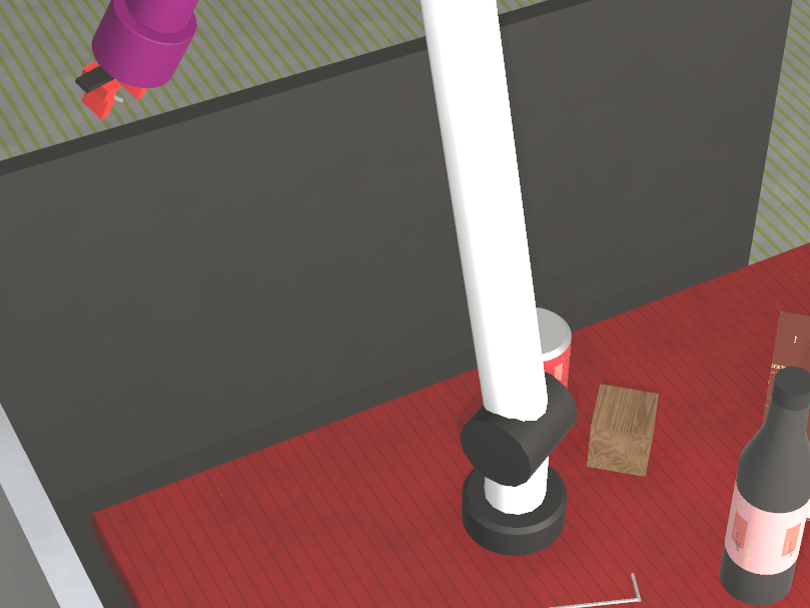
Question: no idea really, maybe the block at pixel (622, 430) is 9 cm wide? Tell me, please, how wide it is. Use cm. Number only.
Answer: 5

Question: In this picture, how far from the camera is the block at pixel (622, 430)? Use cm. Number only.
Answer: 160

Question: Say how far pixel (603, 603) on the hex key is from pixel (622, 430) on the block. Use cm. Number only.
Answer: 16

